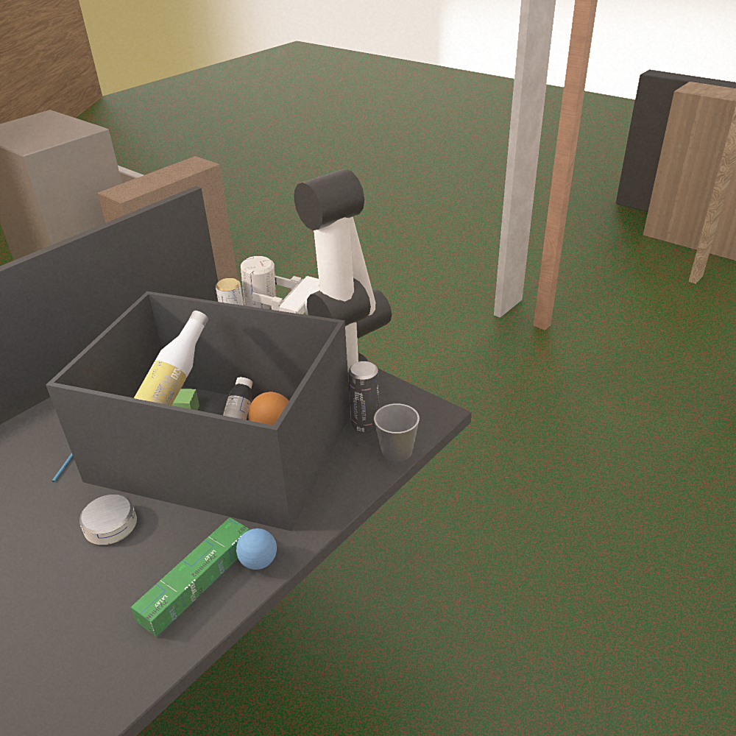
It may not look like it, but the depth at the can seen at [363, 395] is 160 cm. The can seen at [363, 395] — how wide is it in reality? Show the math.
Distance from the camera = 160.0 cm (your figure)
Endpoints: (350, 397), (378, 396)
Apparent span = √((378 - 350)² + (397 - 396)²) = 28 px
Focal length ≈ 720 px
Actual span = distance from the camera · apparent span / focal length = 160.0 · 28 / 720 = 6.2 cm
